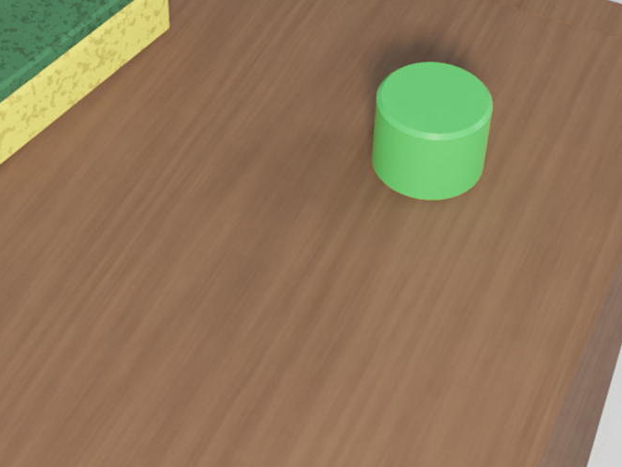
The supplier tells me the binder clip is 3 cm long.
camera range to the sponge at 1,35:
40.7 cm
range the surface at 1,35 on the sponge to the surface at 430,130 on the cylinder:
12.3 cm
